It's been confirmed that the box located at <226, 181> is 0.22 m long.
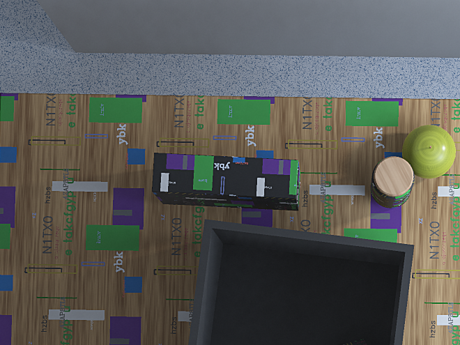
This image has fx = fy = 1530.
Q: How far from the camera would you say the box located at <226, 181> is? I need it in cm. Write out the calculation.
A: Physical size ≈ 22.0 cm (your figure)
Endpoints: (153, 178), (299, 185)
Size in the image = √((299 - 153)² + (185 - 178)²) = 146 px
Distance = focal length · physical size / size in the image = 1530 · 22.0 / 146 = 230.5 cm
